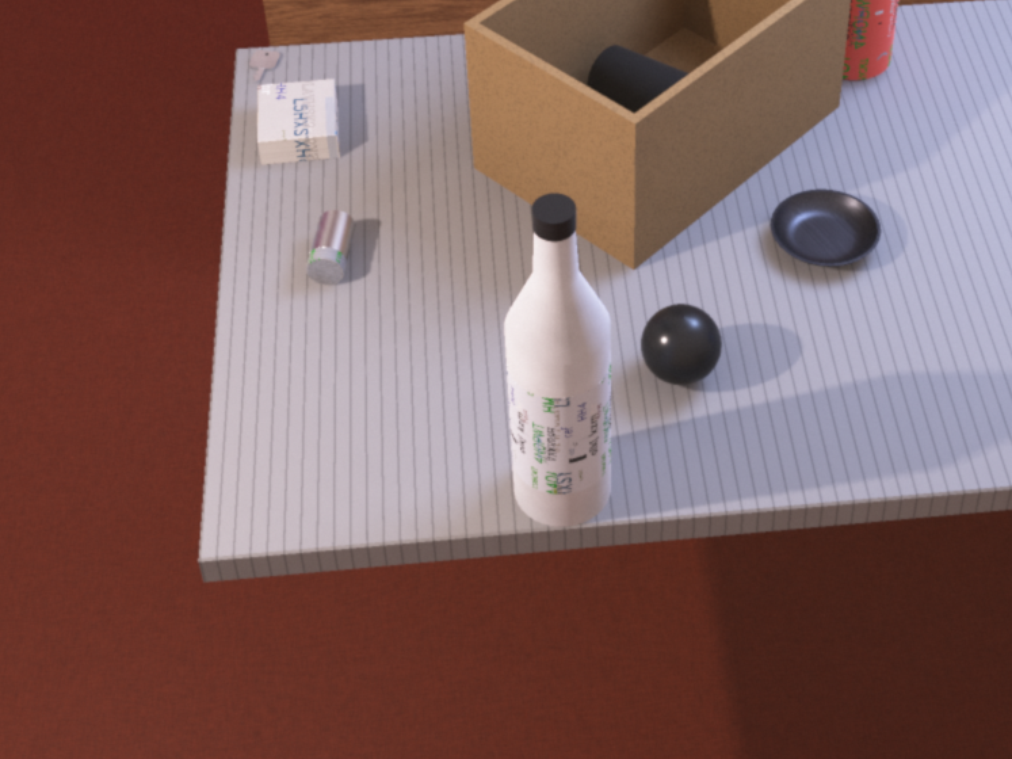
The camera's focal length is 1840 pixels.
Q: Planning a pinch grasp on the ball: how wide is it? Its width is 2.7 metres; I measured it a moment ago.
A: It looks closer to 0.06 metres, so I'd double-check that 2.7 metres.
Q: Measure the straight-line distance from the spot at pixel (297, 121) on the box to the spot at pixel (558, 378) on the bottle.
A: 0.53 metres
